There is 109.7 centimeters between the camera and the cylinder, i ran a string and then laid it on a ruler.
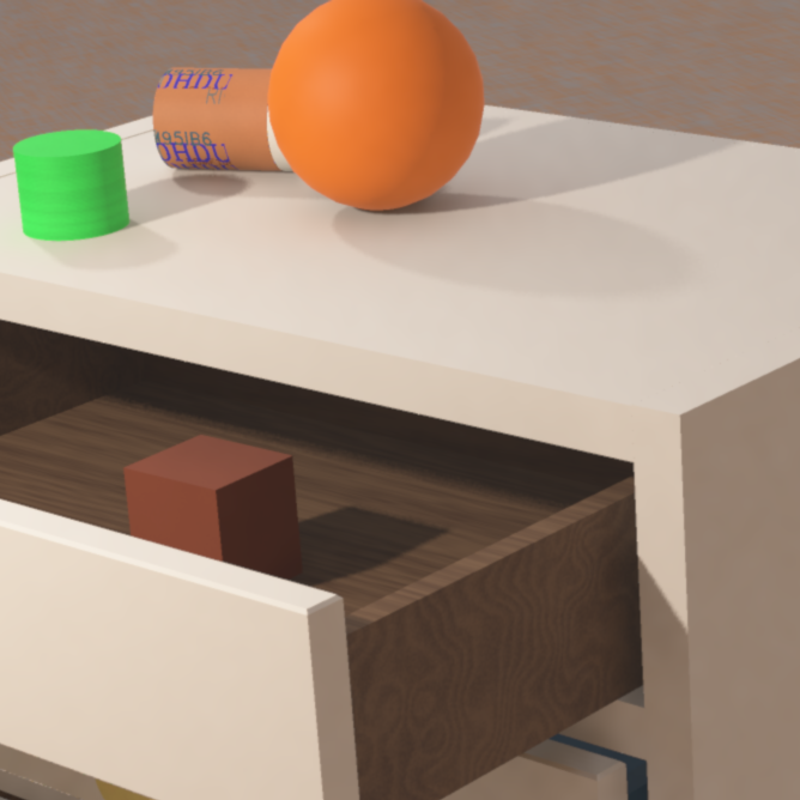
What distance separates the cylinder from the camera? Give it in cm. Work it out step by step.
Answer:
Distance from the camera ≈ 109.7 cm (as stated)
No estimate is needed, so the answer is 109.7 cm.
